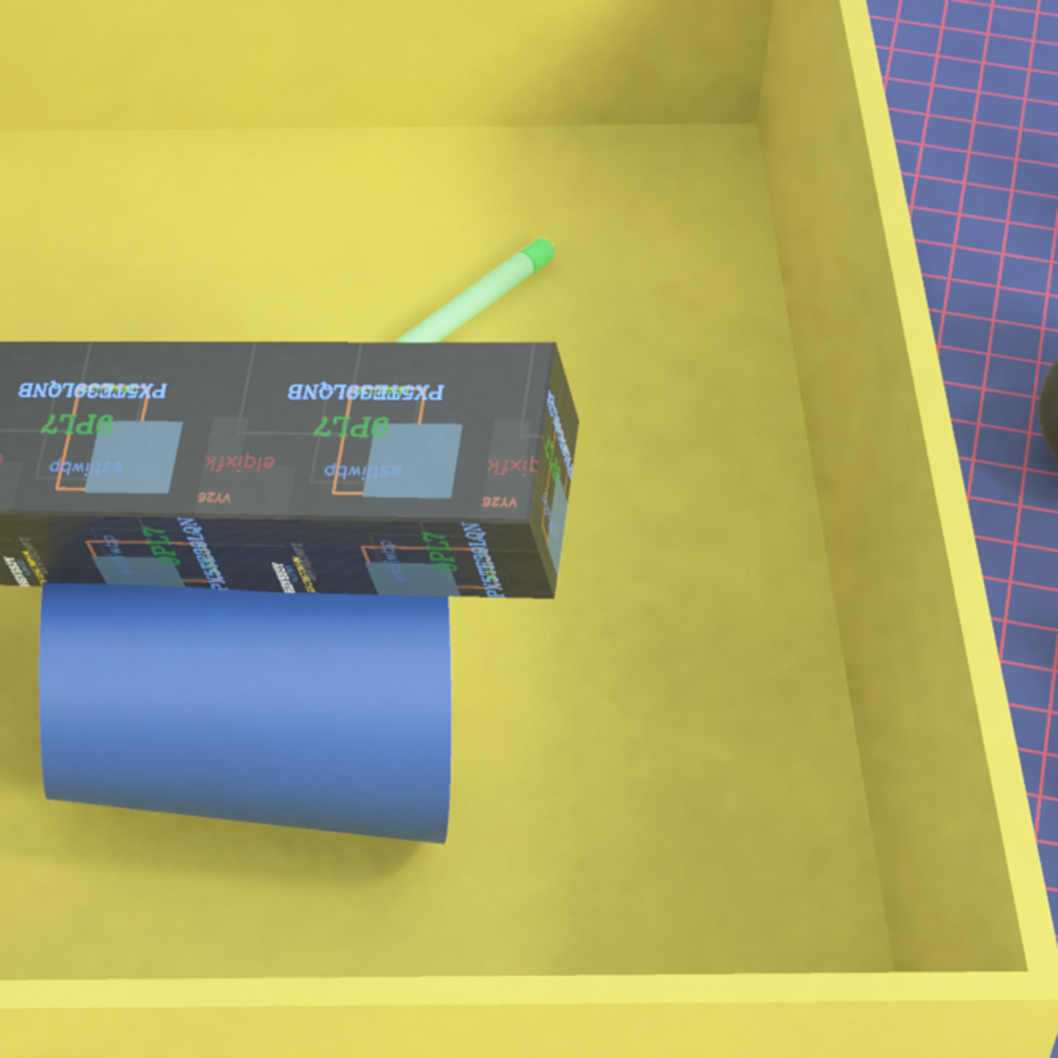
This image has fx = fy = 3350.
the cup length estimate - 10 cm
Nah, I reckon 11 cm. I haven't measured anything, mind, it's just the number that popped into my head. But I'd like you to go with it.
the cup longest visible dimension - 10 cm
